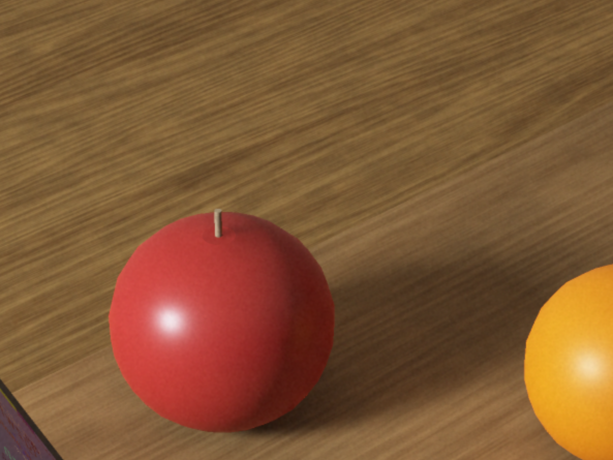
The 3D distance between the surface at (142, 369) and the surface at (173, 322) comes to 2.3 centimeters.
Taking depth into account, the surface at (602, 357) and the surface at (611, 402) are 1.5 centimeters apart.
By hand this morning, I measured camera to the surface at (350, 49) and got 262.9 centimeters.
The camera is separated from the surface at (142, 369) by 58.7 centimeters.
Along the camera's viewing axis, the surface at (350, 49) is 262.9 centimeters out.
